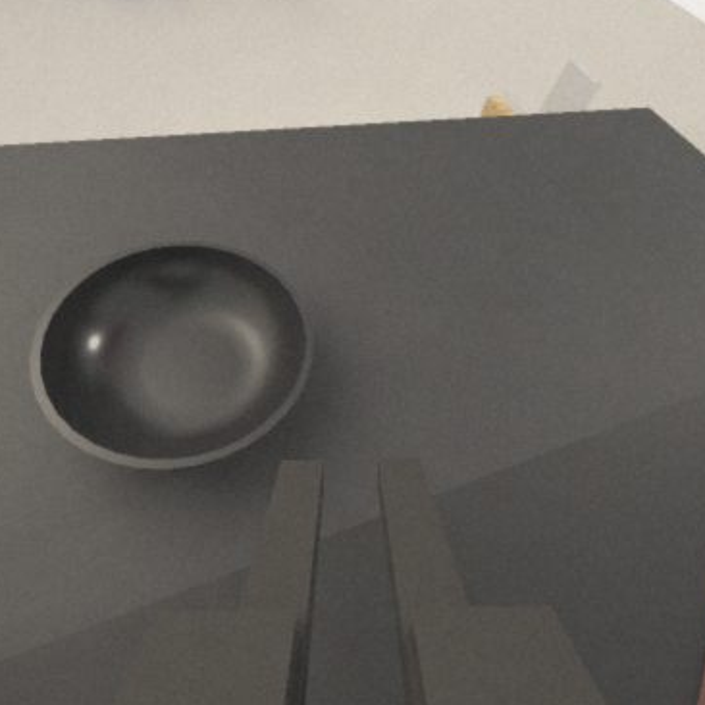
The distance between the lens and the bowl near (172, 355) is 18.1 cm.
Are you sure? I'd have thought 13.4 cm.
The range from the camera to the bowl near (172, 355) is 18.1 cm.
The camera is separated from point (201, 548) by 15.1 cm.
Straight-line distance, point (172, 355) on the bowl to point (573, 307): 22.1 cm.
